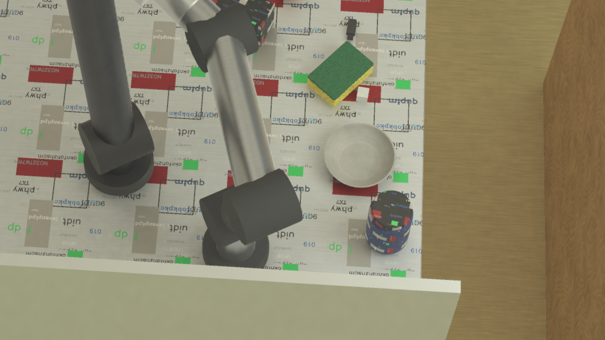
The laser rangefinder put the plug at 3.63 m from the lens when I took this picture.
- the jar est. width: 0.08 m
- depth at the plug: 3.63 m
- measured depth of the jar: 3.32 m
